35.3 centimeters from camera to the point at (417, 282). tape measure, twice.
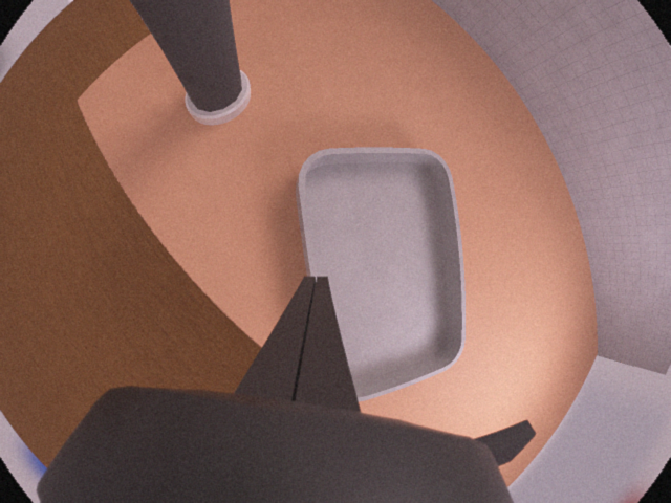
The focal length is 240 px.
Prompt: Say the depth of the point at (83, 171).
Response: approximately 92.3 centimeters

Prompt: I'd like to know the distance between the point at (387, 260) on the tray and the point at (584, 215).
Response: approximately 74.6 centimeters

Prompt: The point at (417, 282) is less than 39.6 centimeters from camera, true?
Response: yep

